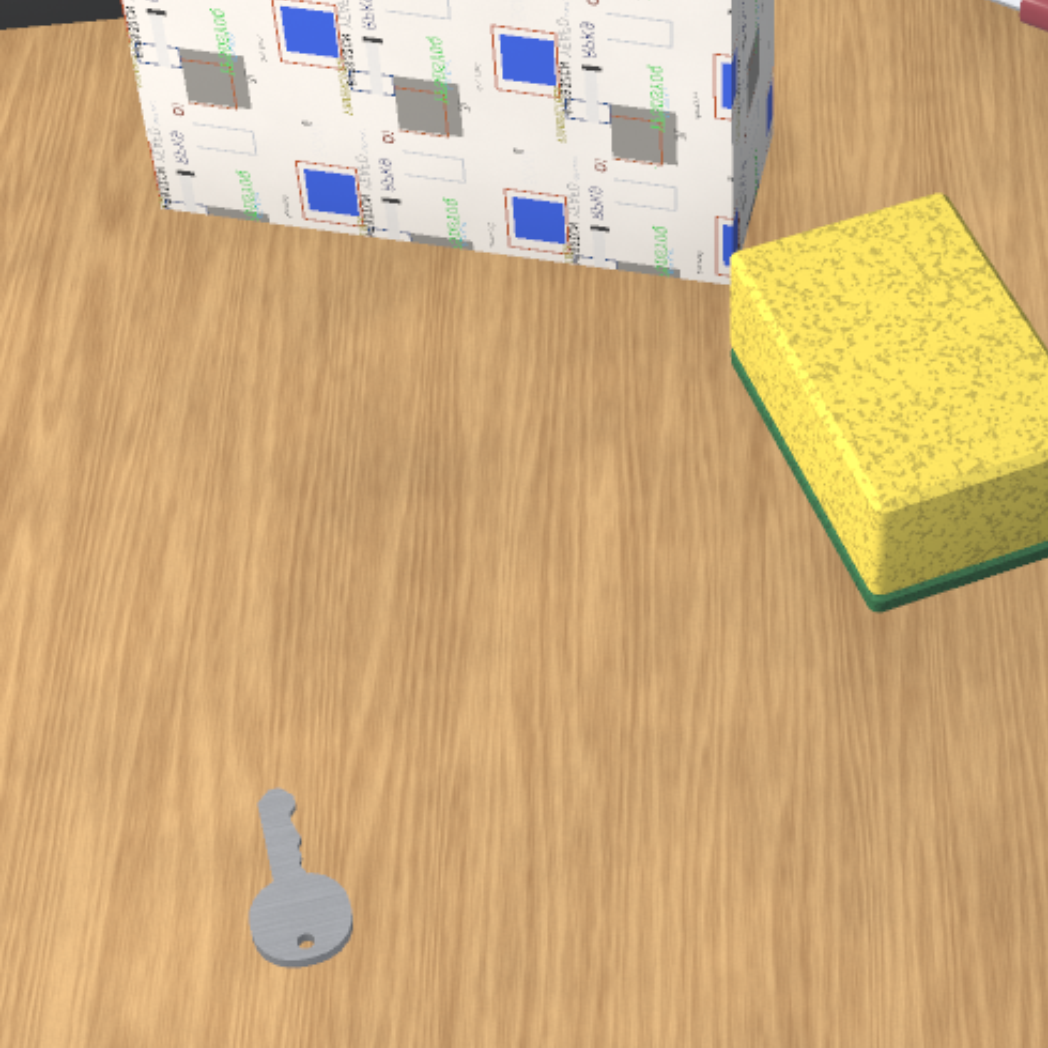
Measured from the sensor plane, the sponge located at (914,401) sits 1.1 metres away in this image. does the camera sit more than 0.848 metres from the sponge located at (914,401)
Yes.

